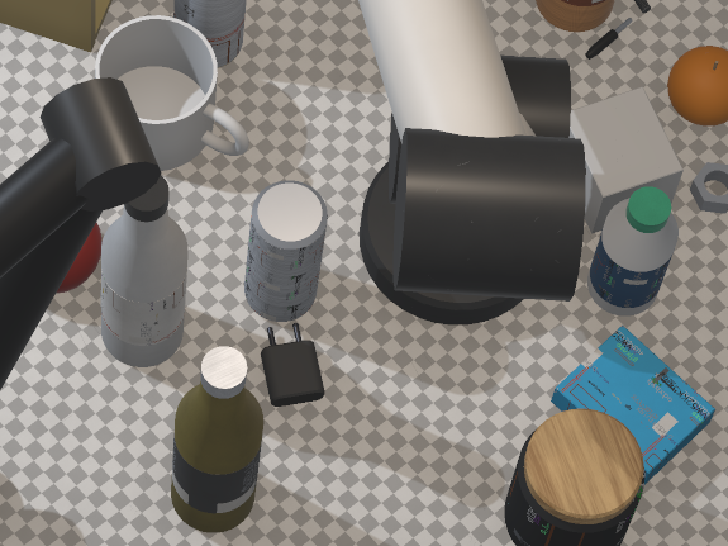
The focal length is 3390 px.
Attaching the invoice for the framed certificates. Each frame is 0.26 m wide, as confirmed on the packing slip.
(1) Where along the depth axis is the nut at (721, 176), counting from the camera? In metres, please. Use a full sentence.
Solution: The distance between the lens and the nut at (721, 176) is 2.54 m.
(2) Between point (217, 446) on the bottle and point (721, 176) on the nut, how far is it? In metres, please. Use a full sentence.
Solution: The straight-line distance between point (721, 176) on the nut and point (217, 446) on the bottle is 0.49 m.
